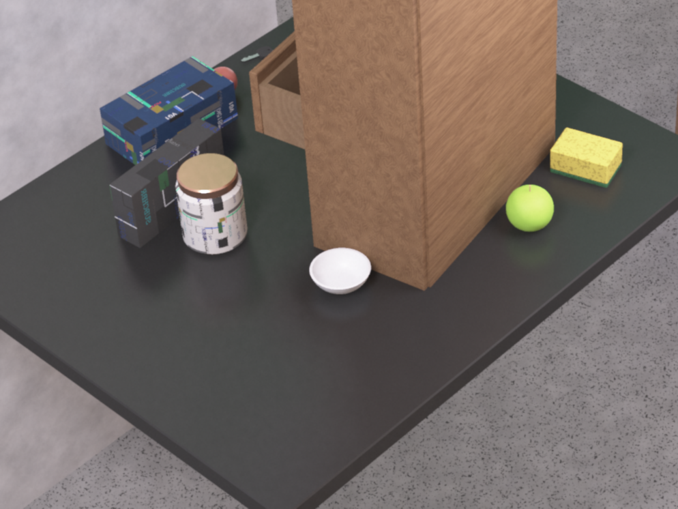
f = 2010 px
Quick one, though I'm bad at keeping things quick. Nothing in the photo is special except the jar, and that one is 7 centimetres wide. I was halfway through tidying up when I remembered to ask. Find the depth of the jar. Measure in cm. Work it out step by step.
Real size = 7.0 cm (given)
Edge pixels: (178, 208), (242, 199)
Apparent size = sqrt((242 - 178)**2 + (208 - 199)**2) = 65 px
Distance = focal length * real size / apparent size = 2010 * 7.0 / 65 = 216.5 cm
